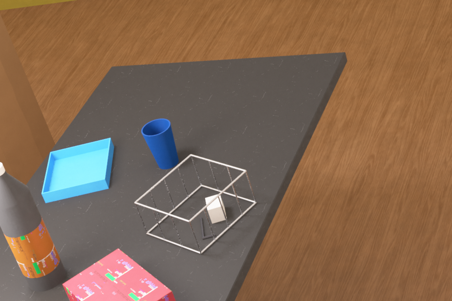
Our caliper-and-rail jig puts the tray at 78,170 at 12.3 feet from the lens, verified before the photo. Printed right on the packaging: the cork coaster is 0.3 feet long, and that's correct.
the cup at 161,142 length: 0.5 feet
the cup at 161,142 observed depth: 11.6 feet
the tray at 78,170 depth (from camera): 12.3 feet
